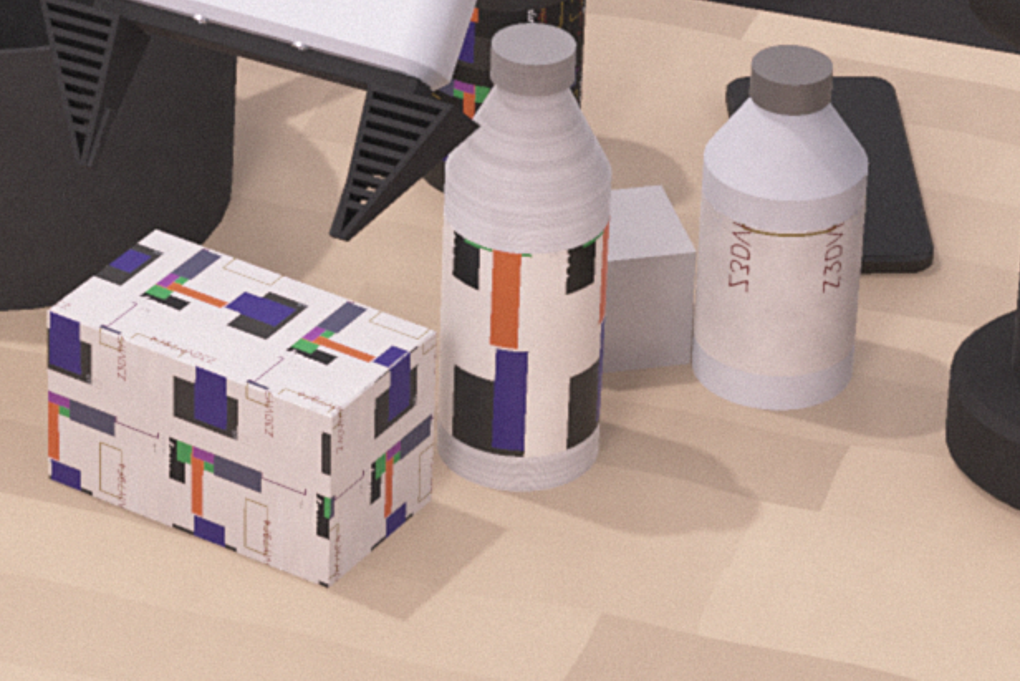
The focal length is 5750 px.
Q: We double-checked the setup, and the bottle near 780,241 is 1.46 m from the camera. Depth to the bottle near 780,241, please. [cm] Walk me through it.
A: Depth ≈ 146.0 cm (from the question)
So the depth is 146.0 cm.
